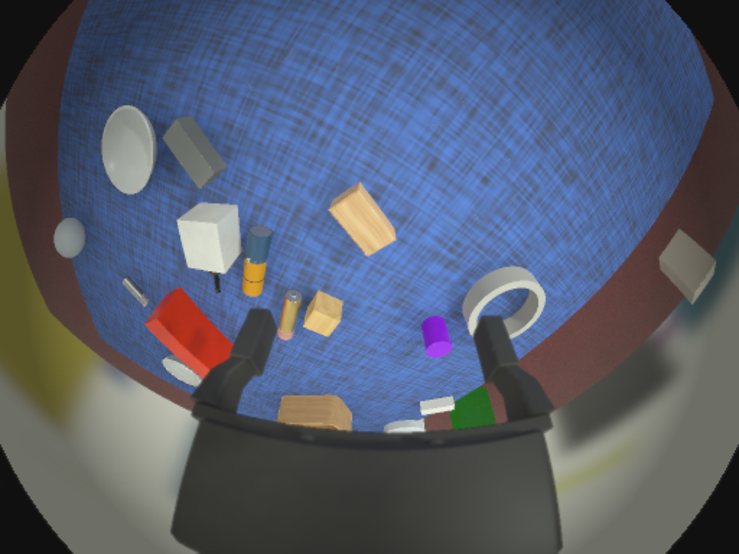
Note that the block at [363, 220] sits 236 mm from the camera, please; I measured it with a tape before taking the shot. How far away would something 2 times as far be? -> 472 mm
